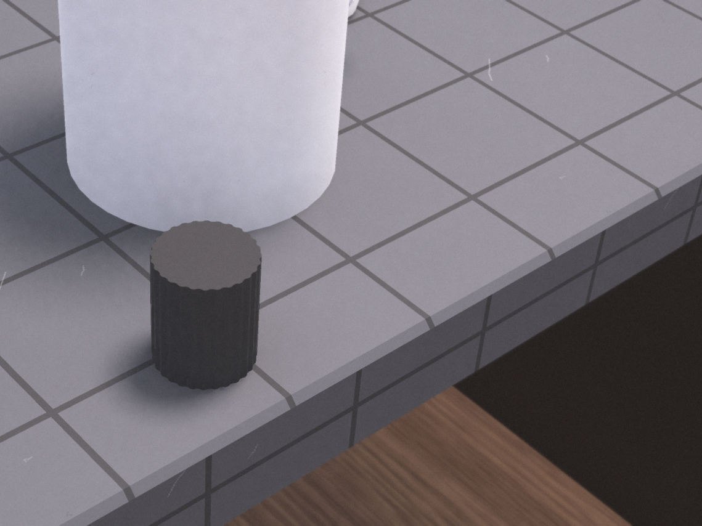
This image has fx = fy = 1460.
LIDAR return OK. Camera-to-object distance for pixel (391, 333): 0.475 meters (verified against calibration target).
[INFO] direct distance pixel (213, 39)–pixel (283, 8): 0.024 meters.
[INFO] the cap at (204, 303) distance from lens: 0.426 meters.
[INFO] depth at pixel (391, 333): 0.475 meters.
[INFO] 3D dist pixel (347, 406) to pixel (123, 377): 0.073 meters.
